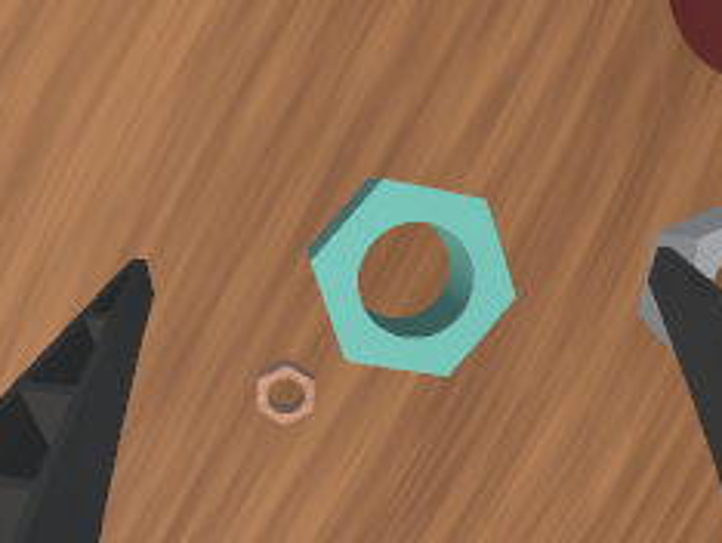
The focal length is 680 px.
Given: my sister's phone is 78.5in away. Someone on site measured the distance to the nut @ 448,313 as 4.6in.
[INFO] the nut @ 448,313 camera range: 4.6in.
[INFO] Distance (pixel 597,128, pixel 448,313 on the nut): 1.9in.
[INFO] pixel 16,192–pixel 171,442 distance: 2.2in.
